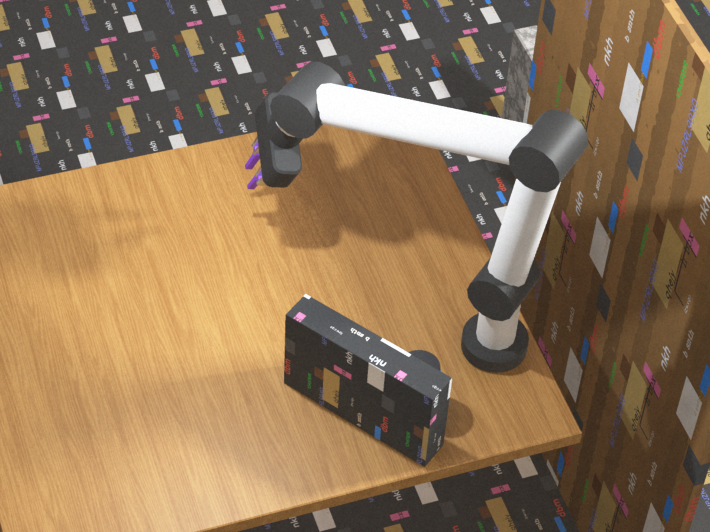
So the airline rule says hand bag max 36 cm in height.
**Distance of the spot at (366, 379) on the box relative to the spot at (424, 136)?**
~40 cm

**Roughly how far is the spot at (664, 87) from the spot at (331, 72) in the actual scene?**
~55 cm

